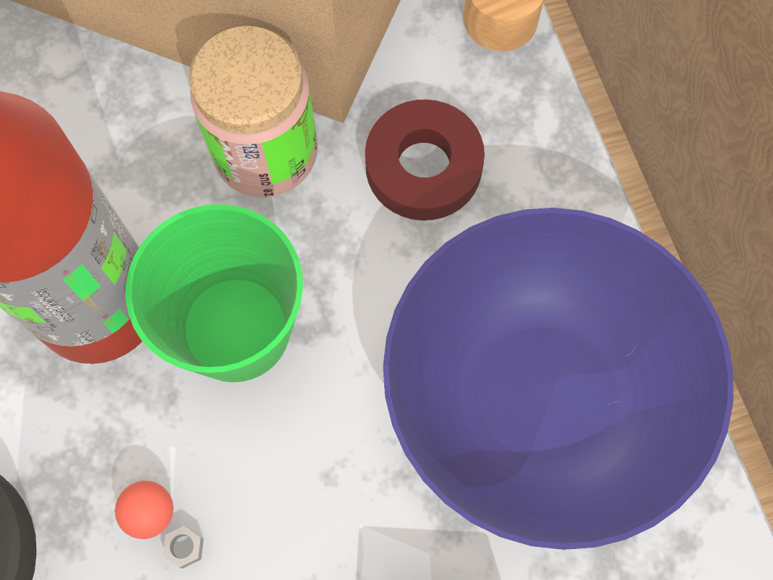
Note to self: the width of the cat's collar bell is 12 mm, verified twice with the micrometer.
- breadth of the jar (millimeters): 62
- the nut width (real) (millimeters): 23
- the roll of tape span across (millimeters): 70
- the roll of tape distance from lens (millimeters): 643
